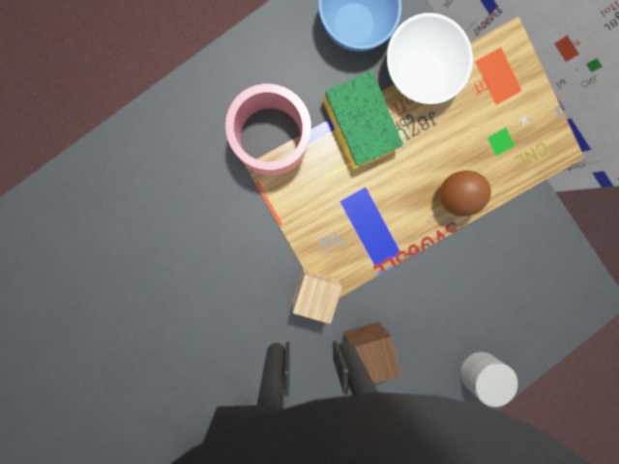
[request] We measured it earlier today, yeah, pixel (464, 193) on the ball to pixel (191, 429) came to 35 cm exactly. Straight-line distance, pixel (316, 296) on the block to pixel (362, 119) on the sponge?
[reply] 16.7 cm
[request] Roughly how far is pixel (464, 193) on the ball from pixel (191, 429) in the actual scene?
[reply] 35 cm
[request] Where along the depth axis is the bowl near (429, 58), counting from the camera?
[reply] 29.3 cm
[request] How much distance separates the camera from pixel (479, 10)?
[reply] 54.1 cm
